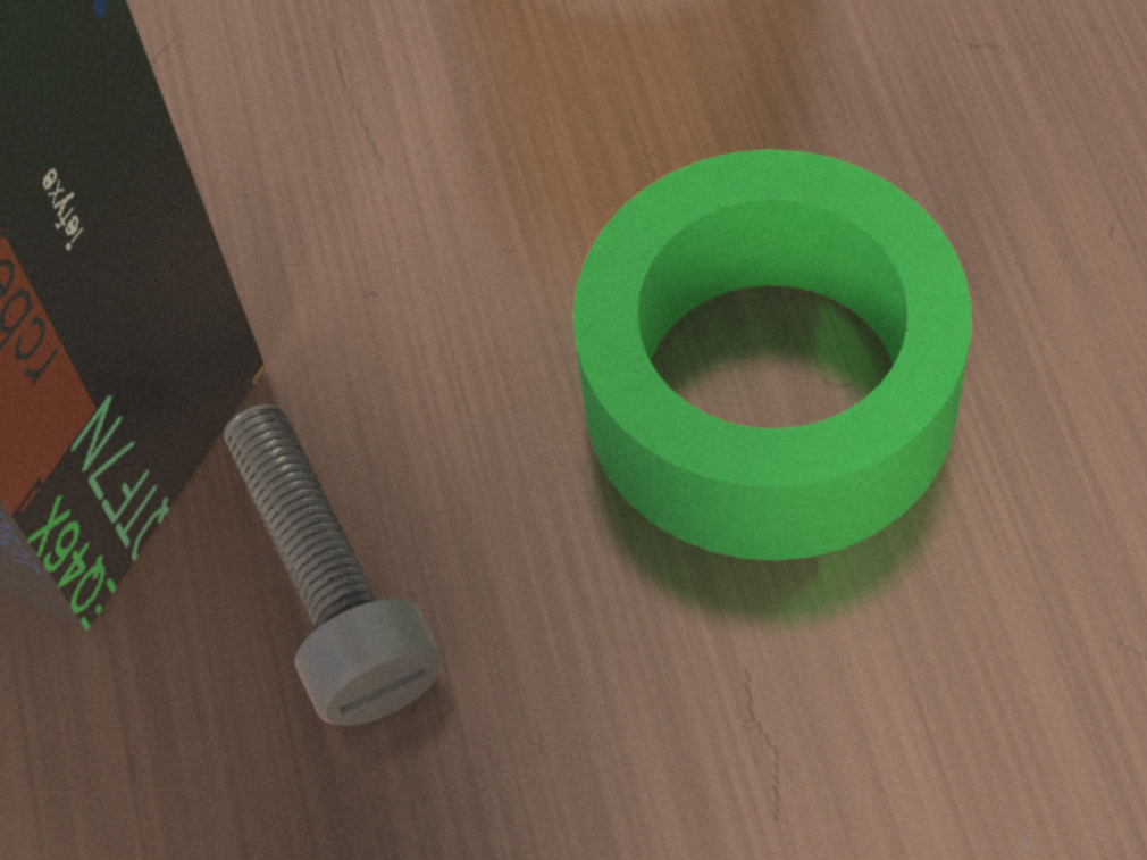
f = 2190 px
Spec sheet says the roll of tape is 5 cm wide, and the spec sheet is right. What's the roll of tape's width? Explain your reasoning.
True span = 5.0 cm (your figure)
So the width is 5.0 cm.
